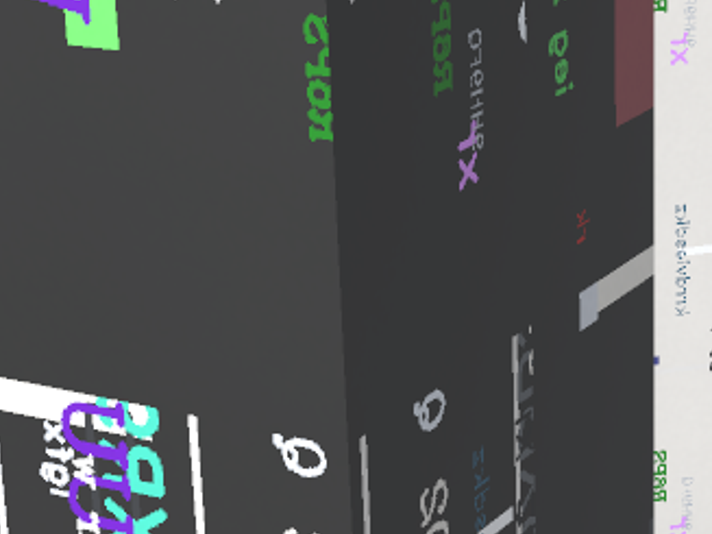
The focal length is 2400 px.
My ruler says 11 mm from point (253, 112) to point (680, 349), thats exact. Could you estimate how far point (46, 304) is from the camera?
20.1 centimetres

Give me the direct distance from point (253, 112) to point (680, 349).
I think there's been a mix-up: it looks like 11.1 centimetres, not 11 mm.

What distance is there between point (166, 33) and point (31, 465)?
4.3 centimetres

